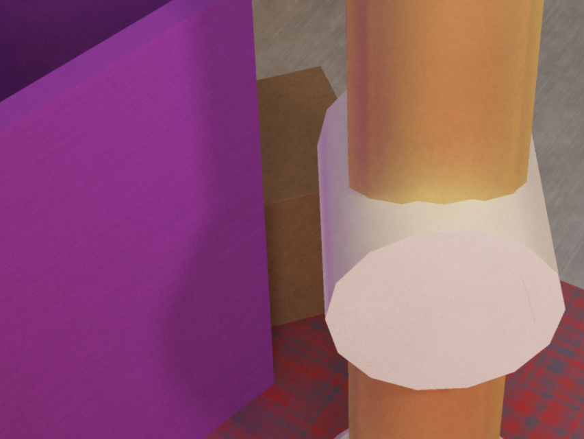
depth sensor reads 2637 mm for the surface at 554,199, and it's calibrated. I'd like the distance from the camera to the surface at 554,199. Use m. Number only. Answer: 2.637
